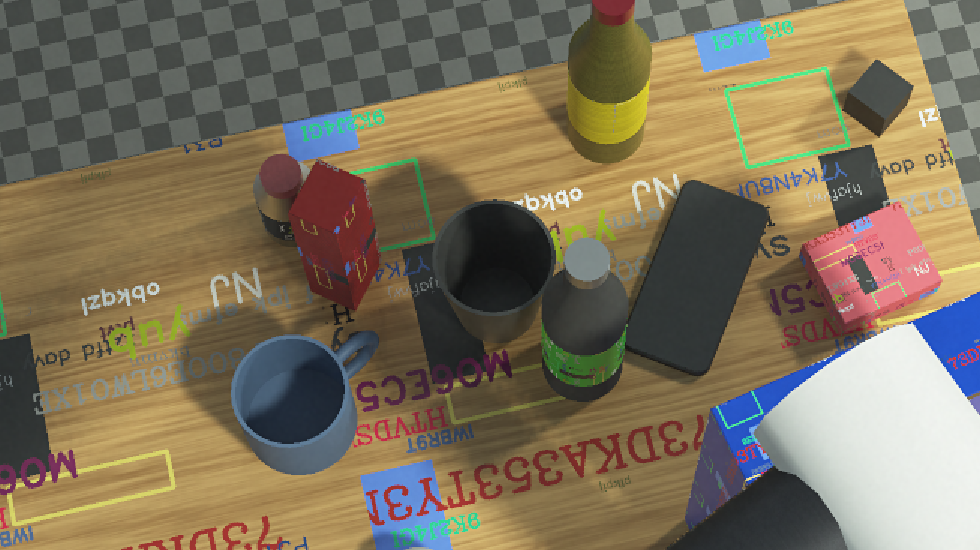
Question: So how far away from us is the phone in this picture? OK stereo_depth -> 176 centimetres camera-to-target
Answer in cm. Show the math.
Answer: Depth ≈ 176.0 cm (given)
There's nothing to calculate: the depth is 176.0 cm.
